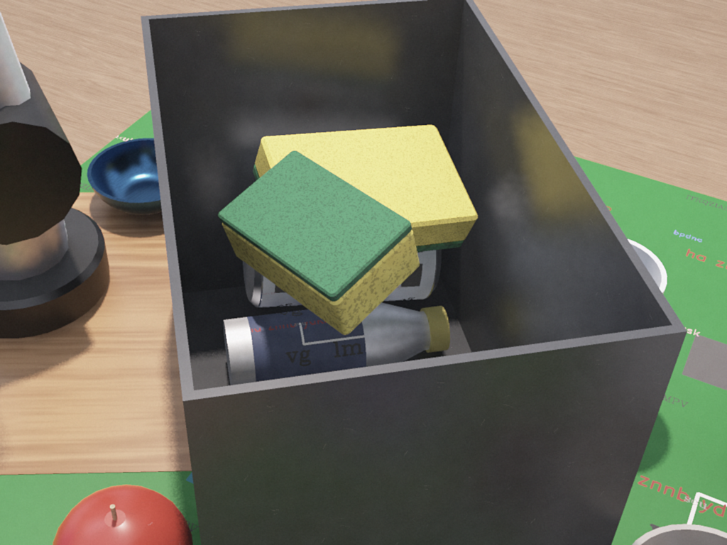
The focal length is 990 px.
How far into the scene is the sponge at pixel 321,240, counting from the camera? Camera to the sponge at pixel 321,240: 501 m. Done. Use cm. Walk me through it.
501 m can't be right, so I'll go by the picture.
True span ≈ 9.2 cm
Endpoints: (251, 185), (393, 290)
Span in the image = √((393 − 251)² + (290 − 185)²) = 177 px
Depth = focal length × true span / span in the image = 990 × 9.2 / 177 = 51.5 cm
